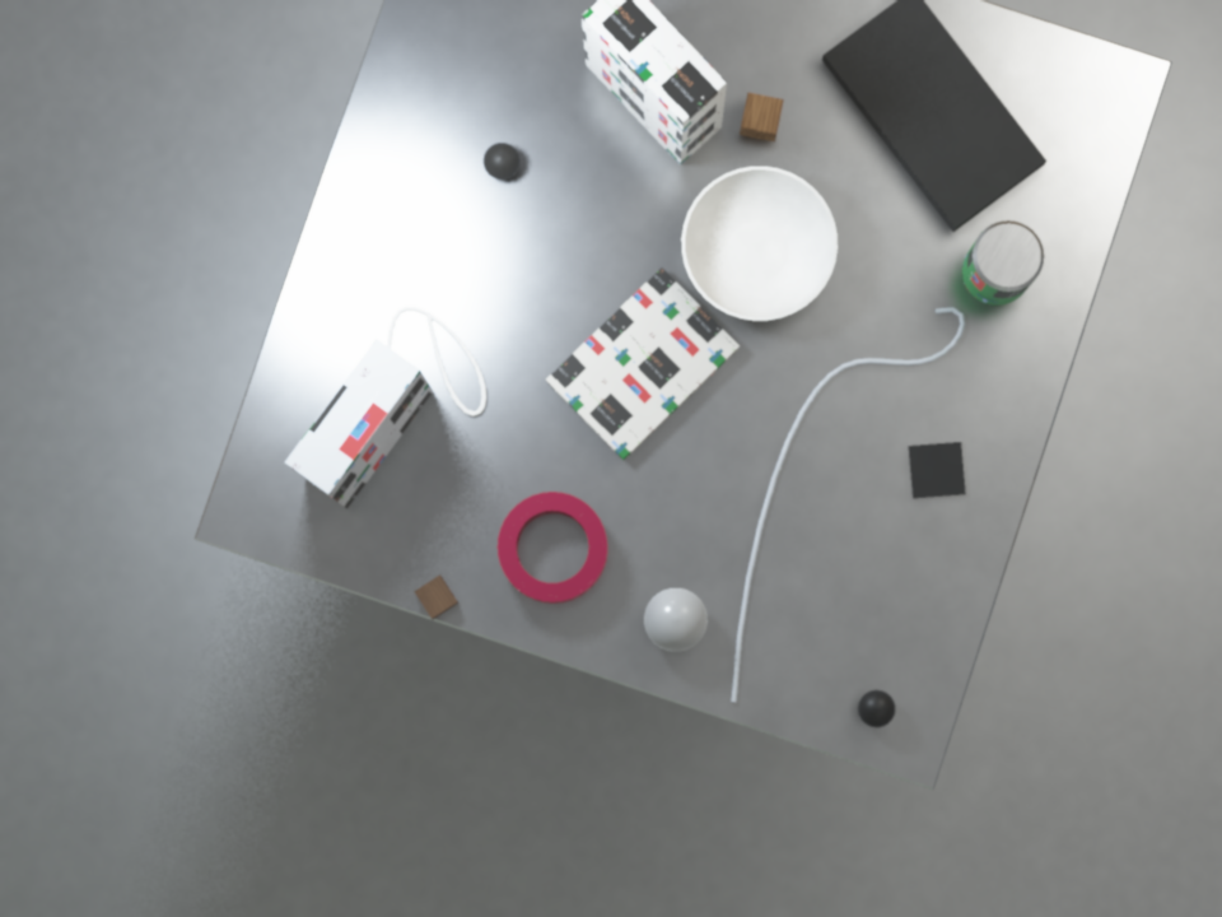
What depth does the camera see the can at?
3.07 m
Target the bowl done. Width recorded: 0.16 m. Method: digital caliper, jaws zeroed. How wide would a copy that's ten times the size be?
1.6 m
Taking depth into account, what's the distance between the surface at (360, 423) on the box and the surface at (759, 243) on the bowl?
0.49 m
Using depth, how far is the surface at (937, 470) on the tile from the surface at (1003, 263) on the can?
0.23 m
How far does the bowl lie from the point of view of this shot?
3.12 m
